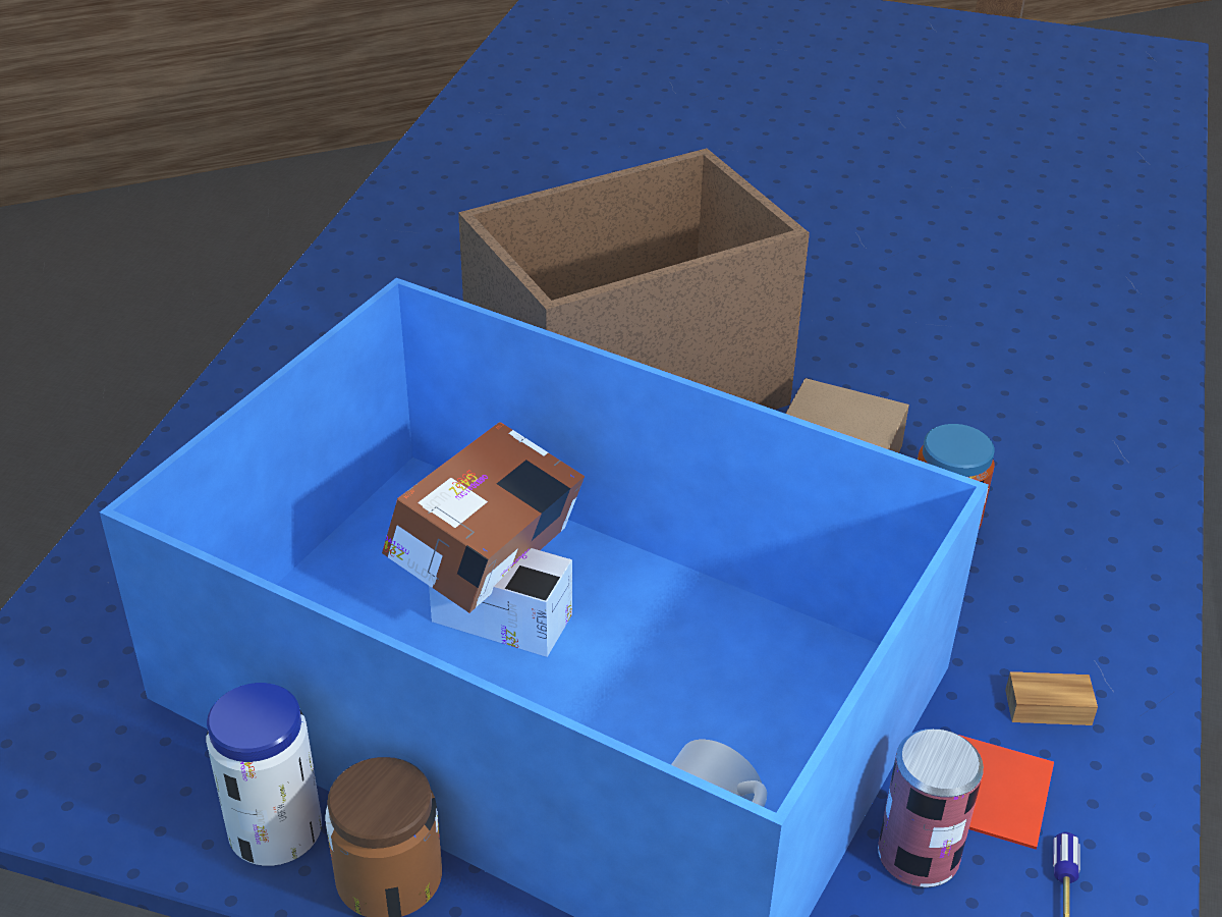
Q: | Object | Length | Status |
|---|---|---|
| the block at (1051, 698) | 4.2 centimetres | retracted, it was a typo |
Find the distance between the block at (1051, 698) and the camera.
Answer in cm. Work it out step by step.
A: True span ≈ 7.6 cm
Endpoints: (1007, 696), (1094, 700)
Span in pixels = √((1094 − 1007)² + (700 − 696)²) = 87 px
Focal length ≈ 1570 px
Depth = focal length × true span / span in pixels = 1570 × 7.6 / 87 = 137.1 cm
